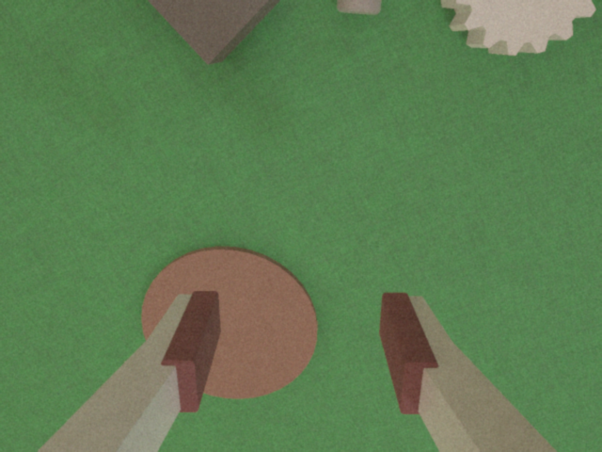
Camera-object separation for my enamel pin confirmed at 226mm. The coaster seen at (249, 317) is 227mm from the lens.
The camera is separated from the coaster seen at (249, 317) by 227mm.
